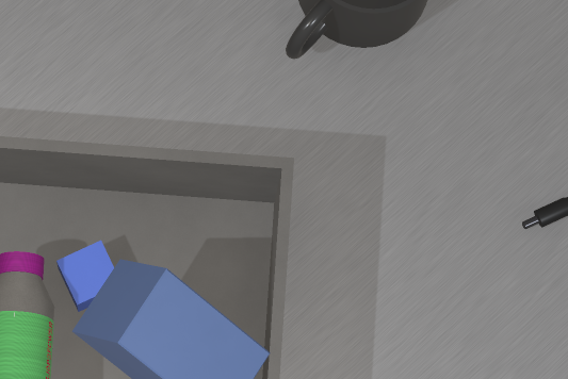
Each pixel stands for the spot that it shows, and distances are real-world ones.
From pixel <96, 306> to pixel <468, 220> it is 1 ft.
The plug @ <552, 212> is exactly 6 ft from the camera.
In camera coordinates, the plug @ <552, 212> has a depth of 6 ft.
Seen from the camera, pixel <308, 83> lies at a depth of 6 ft.
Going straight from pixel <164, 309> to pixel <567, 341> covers 1 ft.
